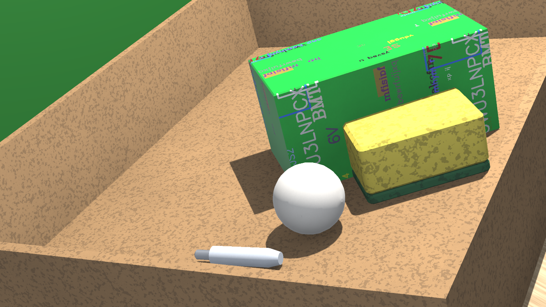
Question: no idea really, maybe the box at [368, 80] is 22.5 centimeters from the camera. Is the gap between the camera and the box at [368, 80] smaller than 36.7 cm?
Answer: No

